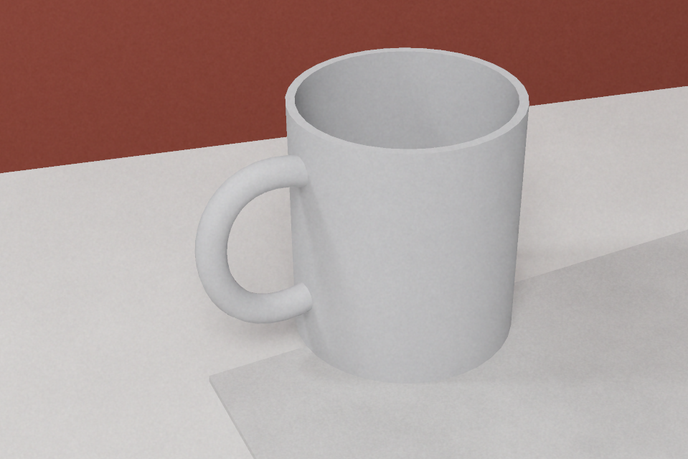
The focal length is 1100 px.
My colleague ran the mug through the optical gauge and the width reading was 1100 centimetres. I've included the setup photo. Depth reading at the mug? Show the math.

1100 centimetres can't be right, so I'll go by the picture.
True size ≈ 10.0 cm
Endpoints: (210, 199), (519, 224)
Apparent size = sqrt((519 - 210)^2 + (224 - 199)^2) = 310 px
Distance = focal length * true size / apparent size = 1100 * 10.0 / 310 = 35.5 cm
